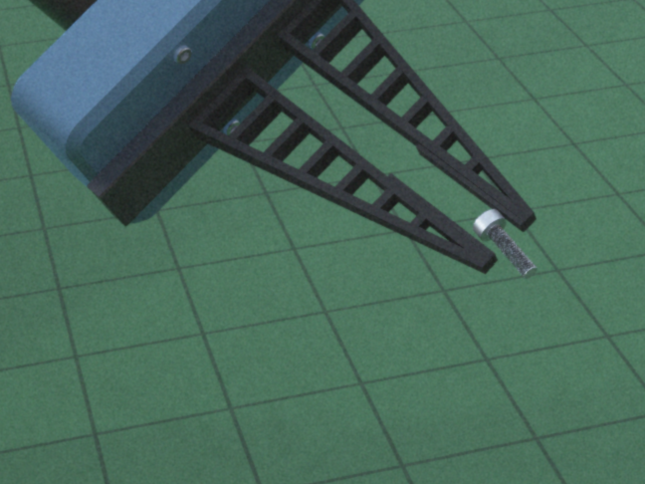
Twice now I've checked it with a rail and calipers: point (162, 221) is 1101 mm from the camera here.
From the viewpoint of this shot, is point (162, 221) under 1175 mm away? yes
